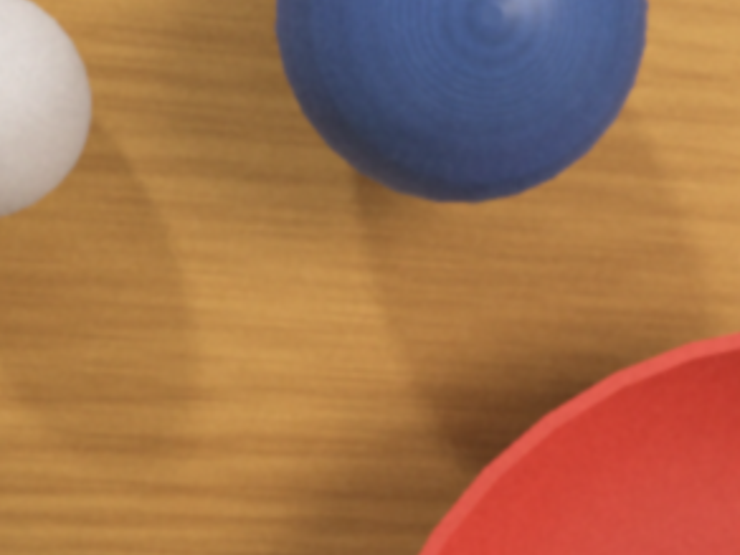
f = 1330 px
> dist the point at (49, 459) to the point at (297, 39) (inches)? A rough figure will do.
4
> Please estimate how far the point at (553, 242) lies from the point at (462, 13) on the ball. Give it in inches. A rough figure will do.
3
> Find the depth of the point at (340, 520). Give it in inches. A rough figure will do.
11
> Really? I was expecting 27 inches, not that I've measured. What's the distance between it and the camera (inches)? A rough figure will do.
11
